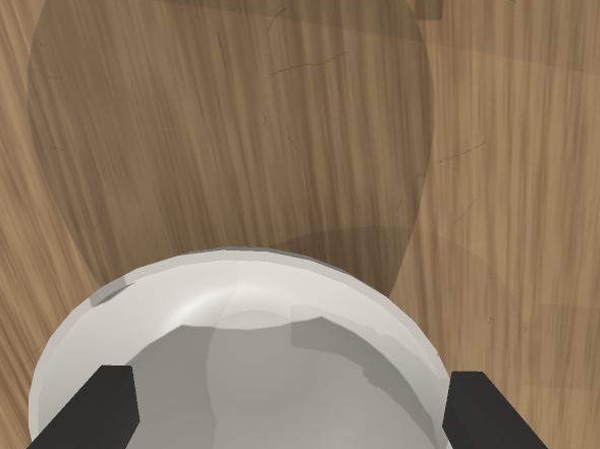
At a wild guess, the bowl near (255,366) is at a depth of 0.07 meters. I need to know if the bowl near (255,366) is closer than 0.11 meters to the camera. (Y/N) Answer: N
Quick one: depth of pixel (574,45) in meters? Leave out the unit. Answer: 0.12
